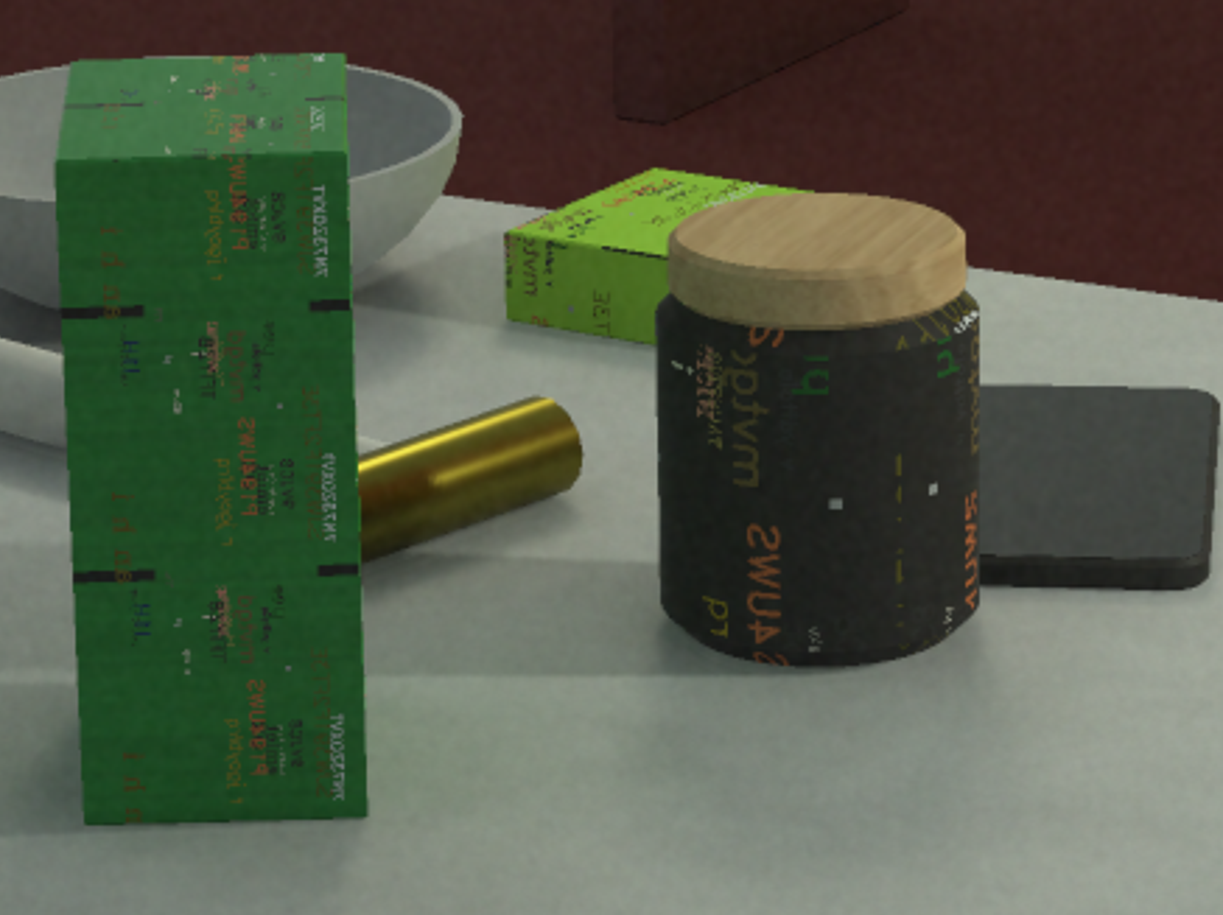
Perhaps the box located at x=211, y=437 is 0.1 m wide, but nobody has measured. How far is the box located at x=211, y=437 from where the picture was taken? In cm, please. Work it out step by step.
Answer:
True size ≈ 6.4 cm
Opposite edges: (68, 444), (356, 435)
Size in pixels = √((356 − 68)² + (444 − 435)²) = 288 px
Focal length ≈ 6050 px
Depth = focal length × true size / size in pixels = 6050 × 6.4 / 288 = 134.4 cm
